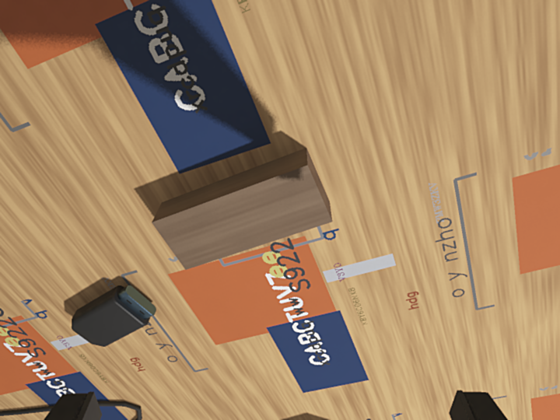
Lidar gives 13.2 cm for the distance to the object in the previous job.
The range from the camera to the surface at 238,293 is 22.1 cm.
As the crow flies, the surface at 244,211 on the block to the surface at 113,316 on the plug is 10 cm.
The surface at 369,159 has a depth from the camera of 17.6 cm.
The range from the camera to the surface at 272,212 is 17.3 cm.
